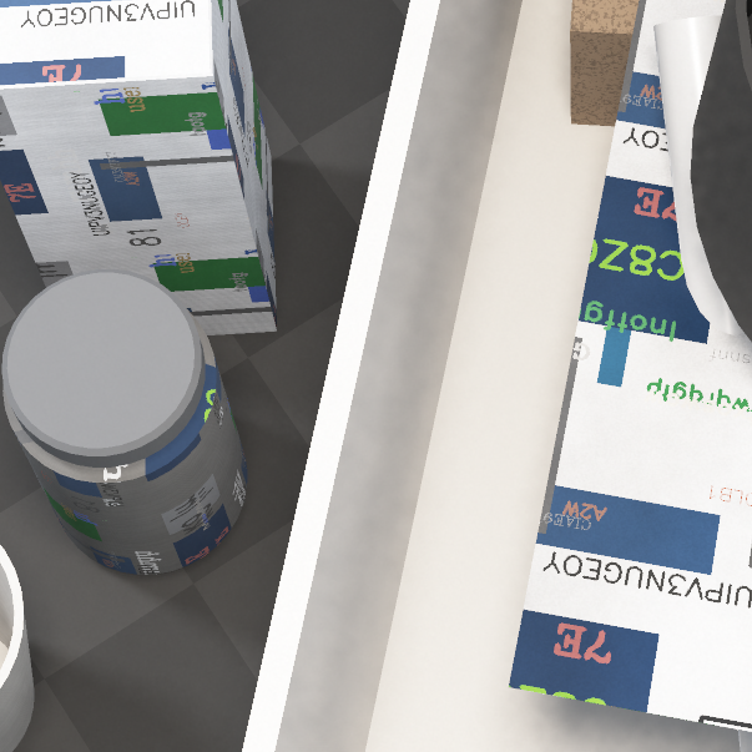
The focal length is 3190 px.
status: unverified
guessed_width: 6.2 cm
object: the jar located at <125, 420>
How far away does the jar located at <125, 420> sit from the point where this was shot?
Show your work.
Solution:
True size ≈ 6.5 cm
Edge pixels: (27, 454), (223, 389)
Size in the image = √((223 - 27)² + (454 - 389)²) = 206 px
Depth = focal length × true size / size in the image = 3190 × 6.5 / 206 = 100.7 cm
